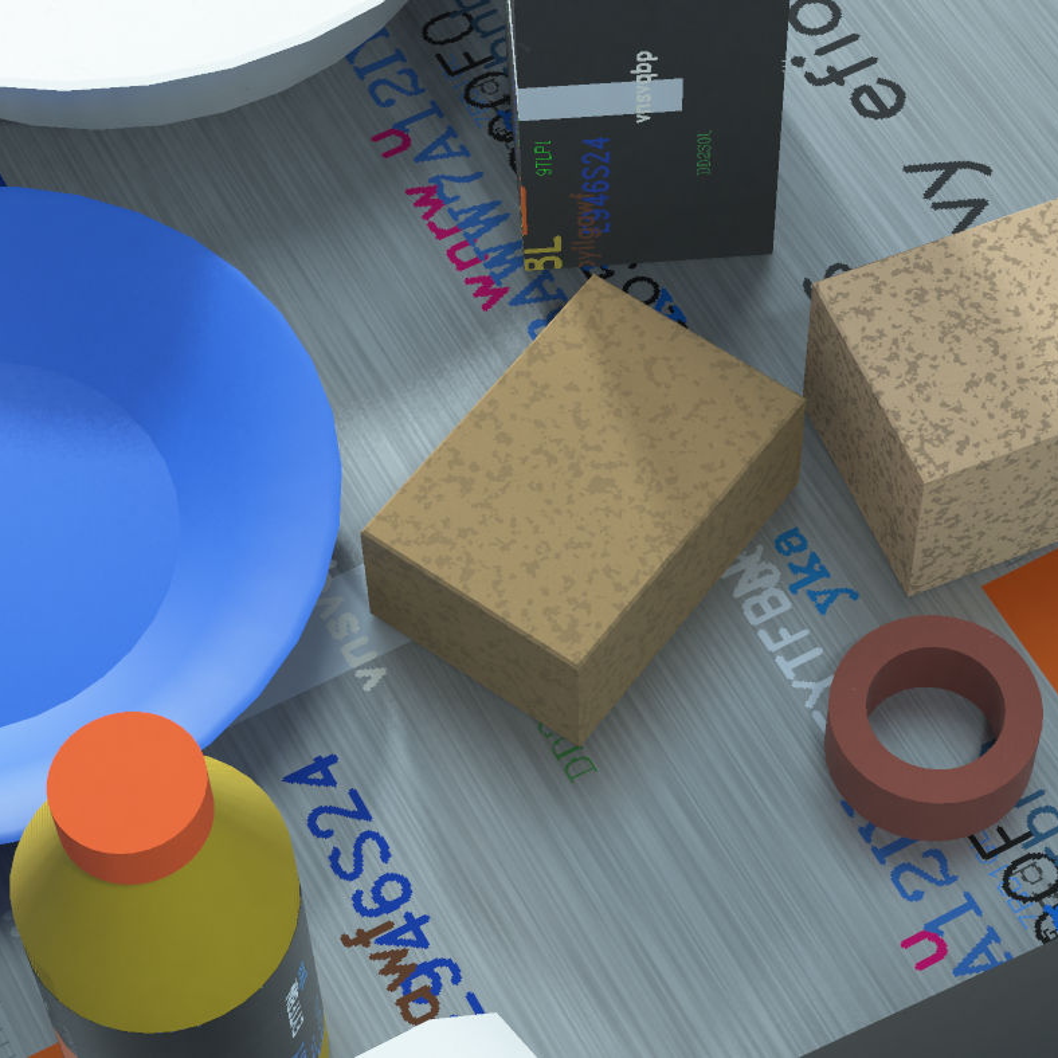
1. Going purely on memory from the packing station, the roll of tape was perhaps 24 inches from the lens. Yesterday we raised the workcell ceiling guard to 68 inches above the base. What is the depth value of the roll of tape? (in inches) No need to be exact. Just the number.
30
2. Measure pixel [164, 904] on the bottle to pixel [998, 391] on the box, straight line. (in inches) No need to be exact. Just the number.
10
